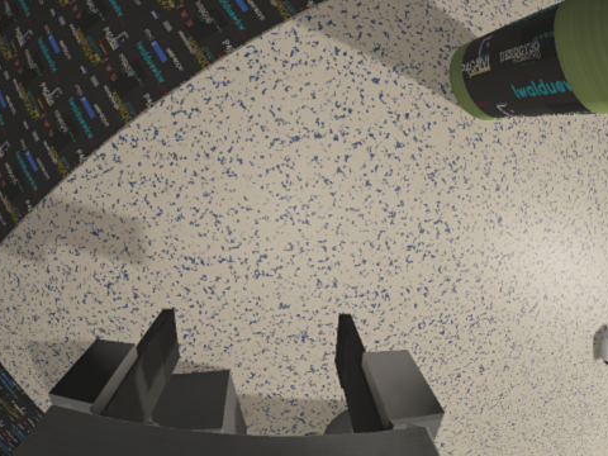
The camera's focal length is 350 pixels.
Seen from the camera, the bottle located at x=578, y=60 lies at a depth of 9 cm.
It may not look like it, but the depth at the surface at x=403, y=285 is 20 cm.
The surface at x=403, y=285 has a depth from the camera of 20 cm.
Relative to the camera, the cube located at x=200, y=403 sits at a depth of 17 cm.
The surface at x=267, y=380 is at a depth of 20 cm.
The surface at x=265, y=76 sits 17 cm from the camera.
